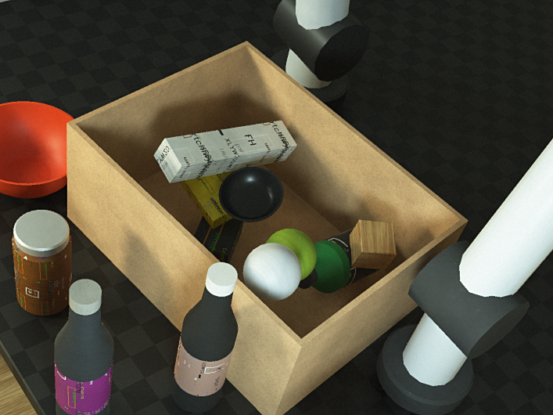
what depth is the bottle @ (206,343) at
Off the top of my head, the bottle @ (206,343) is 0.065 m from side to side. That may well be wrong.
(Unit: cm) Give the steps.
True size ≈ 5.7 cm
Edges: (181, 332), (234, 342)
Apparent size = sqrt((234 - 181)^2 + (342 - 332)^2) = 54 px
Focal length ≈ 850 px
Distance from the camera = focal length * true size / apparent size = 850 * 5.7 / 54 = 89.7 cm
